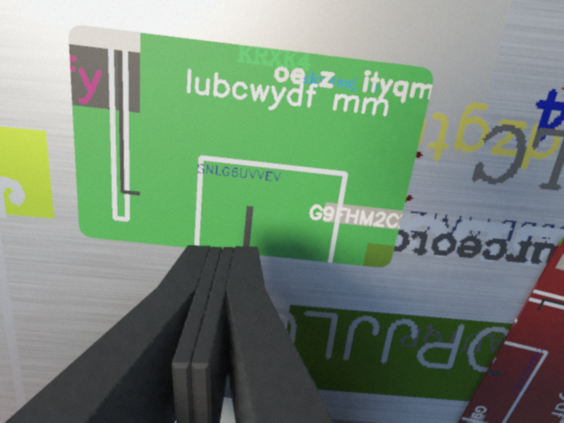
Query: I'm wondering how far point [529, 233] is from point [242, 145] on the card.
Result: 8 cm.
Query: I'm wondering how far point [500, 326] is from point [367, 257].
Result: 5 cm.
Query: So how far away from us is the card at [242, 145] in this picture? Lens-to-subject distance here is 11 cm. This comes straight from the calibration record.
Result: 11 cm.
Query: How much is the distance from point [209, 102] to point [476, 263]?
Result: 8 cm.
